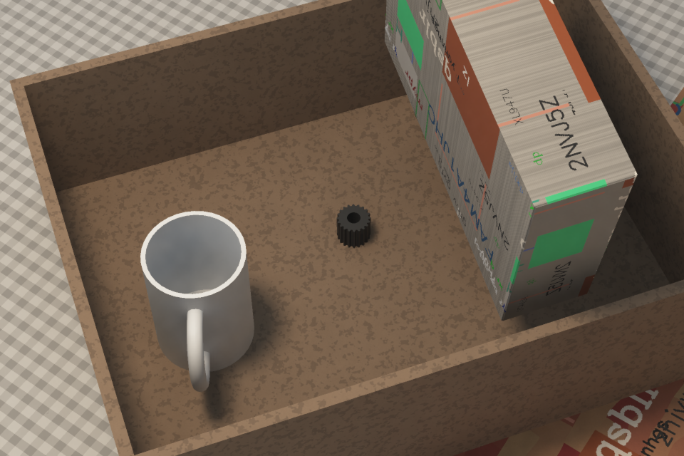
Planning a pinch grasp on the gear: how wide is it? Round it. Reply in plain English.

Edge to edge, the gear spans 2 centimeters.

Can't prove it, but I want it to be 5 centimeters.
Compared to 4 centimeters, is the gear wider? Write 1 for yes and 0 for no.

0

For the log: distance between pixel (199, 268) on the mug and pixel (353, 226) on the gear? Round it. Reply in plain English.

As the crow flies, pixel (199, 268) on the mug to pixel (353, 226) on the gear is 11 centimeters.

